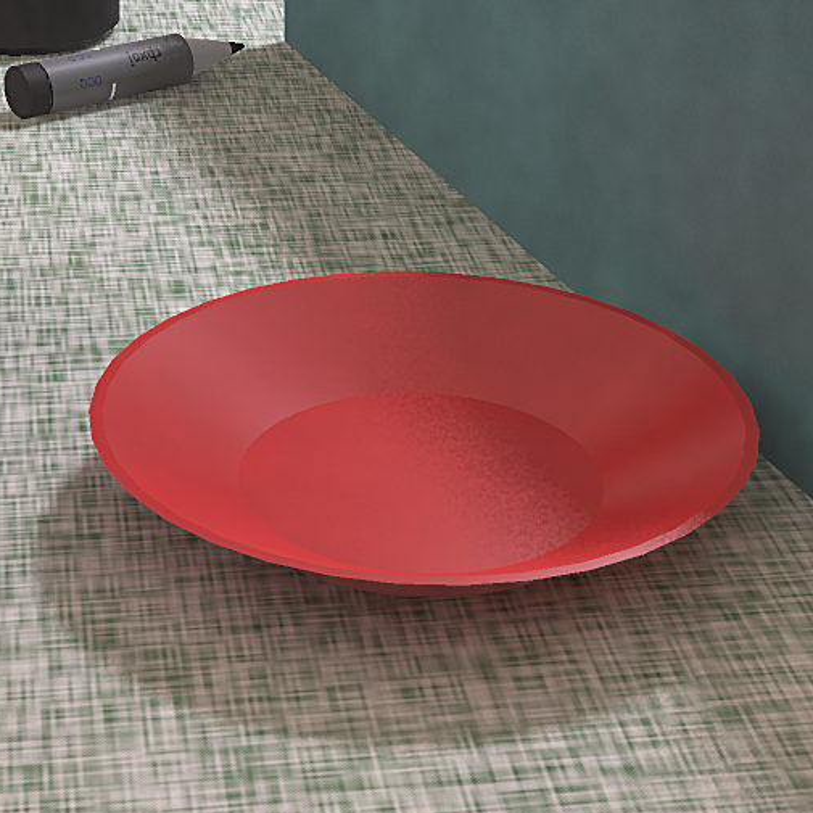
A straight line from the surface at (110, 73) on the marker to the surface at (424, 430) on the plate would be 25.5cm long.
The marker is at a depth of 69.9cm.
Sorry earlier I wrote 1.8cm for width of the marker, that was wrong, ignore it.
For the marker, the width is 1.7cm.
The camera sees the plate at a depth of 50.2cm.
